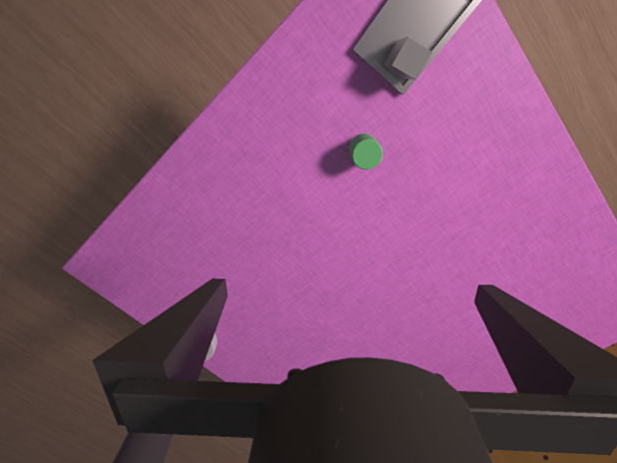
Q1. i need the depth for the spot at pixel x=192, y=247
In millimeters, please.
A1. roughly 535mm

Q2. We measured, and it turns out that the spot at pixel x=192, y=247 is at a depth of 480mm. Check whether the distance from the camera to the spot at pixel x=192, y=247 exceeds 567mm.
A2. no

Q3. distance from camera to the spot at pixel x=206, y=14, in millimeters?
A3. roughly 953mm

